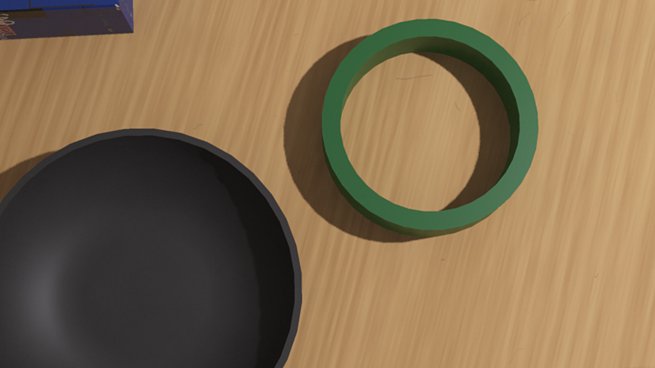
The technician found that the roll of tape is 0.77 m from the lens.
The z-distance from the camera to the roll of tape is 0.77 m.
